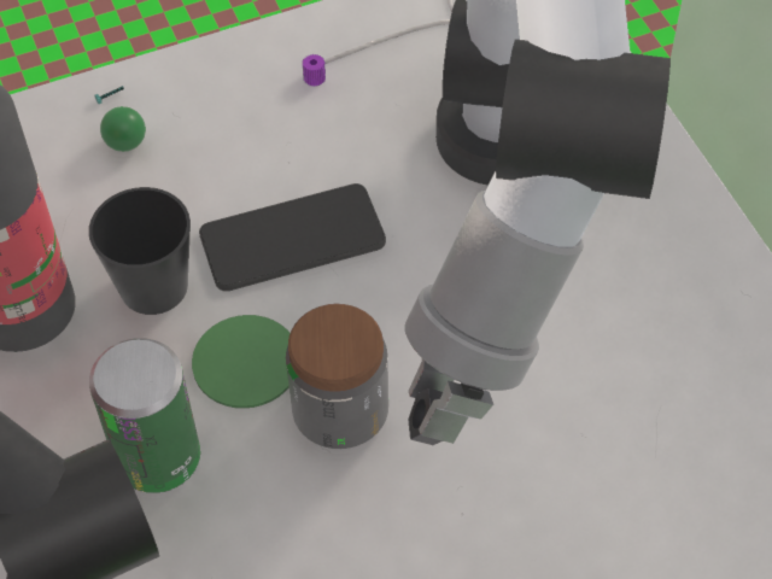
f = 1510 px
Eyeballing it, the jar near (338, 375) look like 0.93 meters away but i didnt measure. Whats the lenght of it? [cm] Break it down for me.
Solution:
Depth ≈ 113.8 cm
Edges: (337, 304), (337, 448)
Span in pixels = 448 - 304 = 144 px
Physical span = depth · span in pixels / focal length = 113.8 · 144 / 1510 = 10.9 cm
